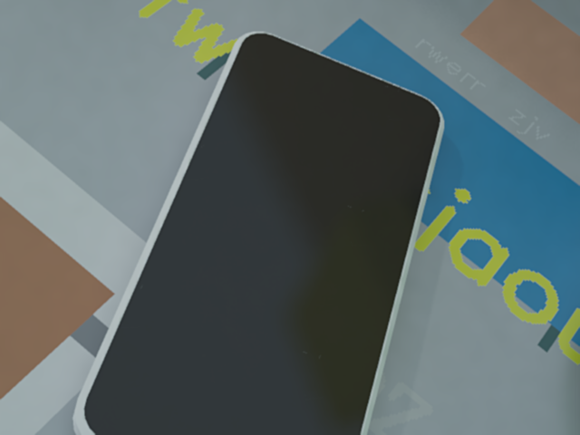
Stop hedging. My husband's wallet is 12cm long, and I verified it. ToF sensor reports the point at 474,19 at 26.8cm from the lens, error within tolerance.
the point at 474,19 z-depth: 26.8cm
